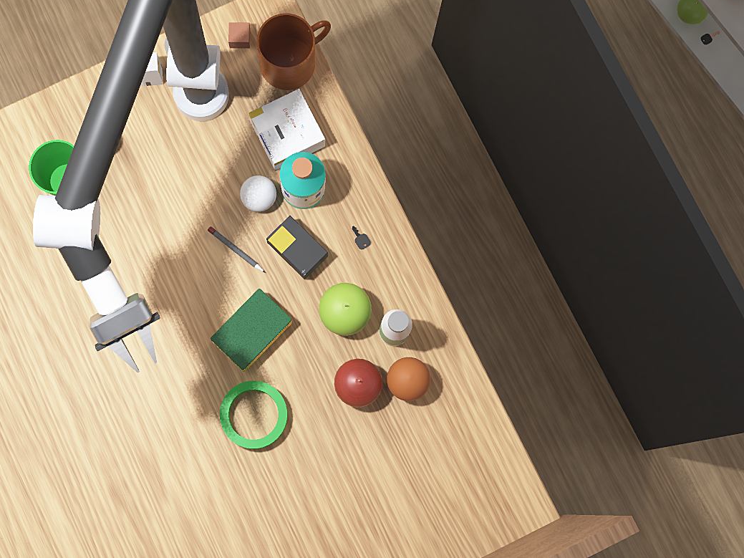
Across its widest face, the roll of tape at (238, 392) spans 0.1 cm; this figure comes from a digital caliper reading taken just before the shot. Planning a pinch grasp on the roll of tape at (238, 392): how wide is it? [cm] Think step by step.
0.1 cm can't be right, so I'll go by the picture.
Distance ~ 225.4 cm
Edges: (220, 414), (286, 414)
Apparent size = 286 - 220 = 66 px
Focal length ~ 1480 px
Real size = distance * apparent size / focal length = 225.4 * 66 / 1480 = 10.1 cm
